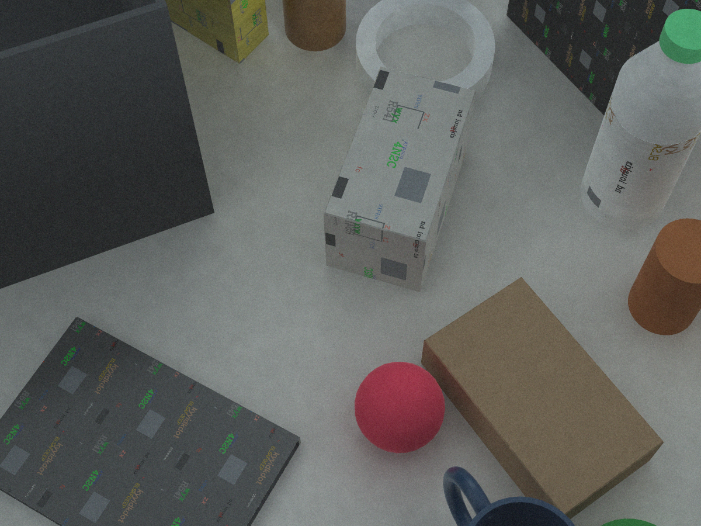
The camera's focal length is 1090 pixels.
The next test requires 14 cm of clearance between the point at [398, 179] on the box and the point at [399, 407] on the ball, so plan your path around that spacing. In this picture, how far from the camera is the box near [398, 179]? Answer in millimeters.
707
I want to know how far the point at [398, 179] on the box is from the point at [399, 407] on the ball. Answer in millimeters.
151
